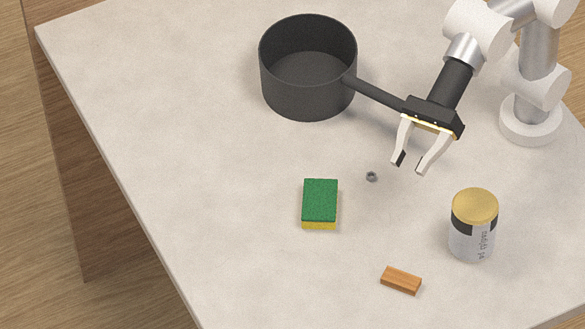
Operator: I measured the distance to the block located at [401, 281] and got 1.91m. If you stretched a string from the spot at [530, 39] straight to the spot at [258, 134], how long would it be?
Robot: 0.37m
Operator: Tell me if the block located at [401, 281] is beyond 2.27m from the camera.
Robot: Nope
